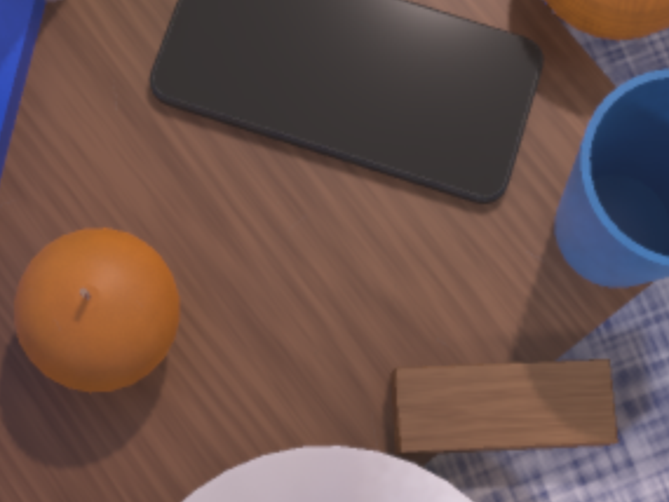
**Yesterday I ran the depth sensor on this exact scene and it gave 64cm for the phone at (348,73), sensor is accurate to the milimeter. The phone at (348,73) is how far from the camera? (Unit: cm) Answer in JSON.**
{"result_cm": 64}

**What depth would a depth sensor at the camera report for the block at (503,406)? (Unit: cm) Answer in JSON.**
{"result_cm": 59.6}

